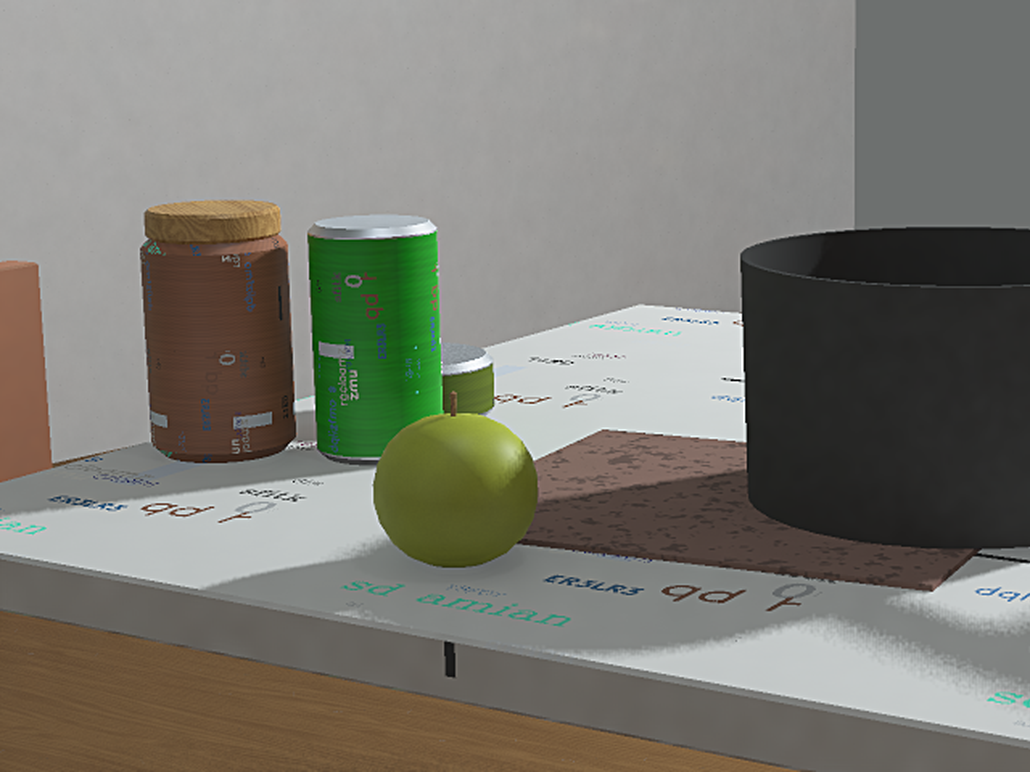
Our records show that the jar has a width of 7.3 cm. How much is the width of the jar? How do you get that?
Actual size ≈ 7.3 cm (from the question)
Answer: 7.3 cm
